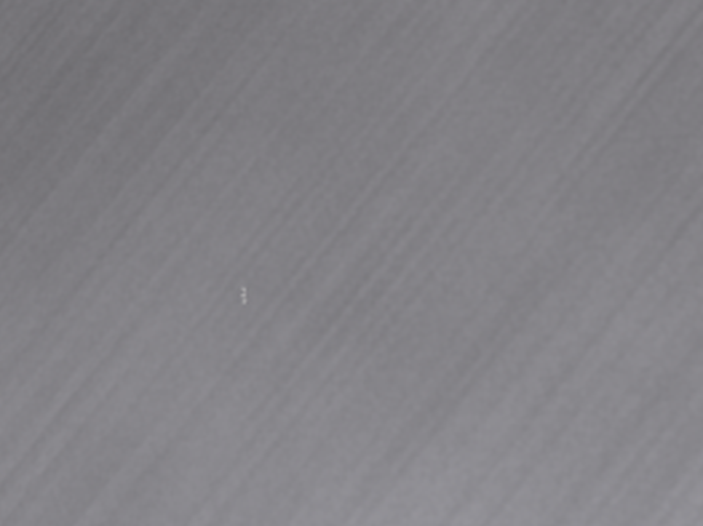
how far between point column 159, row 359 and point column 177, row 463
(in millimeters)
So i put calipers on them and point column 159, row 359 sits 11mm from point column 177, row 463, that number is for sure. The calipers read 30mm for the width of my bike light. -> 11mm
